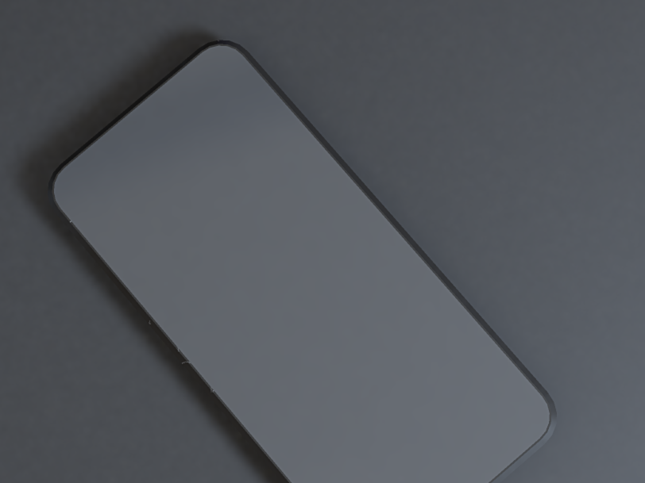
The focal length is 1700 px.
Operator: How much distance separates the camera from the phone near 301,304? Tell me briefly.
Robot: Estimated at 45 cm.
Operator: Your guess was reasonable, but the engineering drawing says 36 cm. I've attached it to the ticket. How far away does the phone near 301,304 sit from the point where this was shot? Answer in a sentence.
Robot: You said it's 36 cm.
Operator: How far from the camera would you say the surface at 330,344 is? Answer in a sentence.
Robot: It's 36 cm away.
